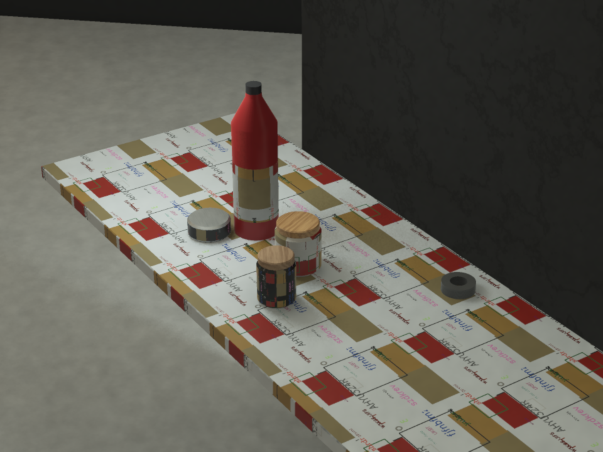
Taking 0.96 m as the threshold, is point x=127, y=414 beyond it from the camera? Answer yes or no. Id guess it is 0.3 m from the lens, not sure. yes
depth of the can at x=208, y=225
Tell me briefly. About 2.56 m from the camera.
